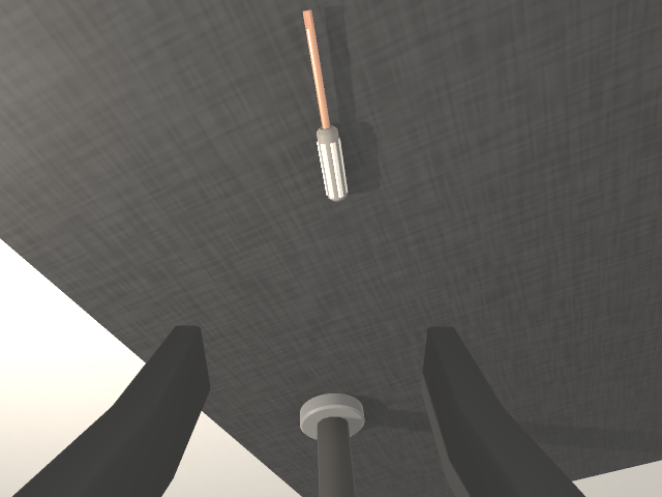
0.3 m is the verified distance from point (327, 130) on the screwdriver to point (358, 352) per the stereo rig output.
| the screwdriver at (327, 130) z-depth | 0.31 m |
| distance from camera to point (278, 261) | 0.4 m |
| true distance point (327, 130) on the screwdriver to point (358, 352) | 0.3 m |
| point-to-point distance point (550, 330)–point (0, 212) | 0.62 m |
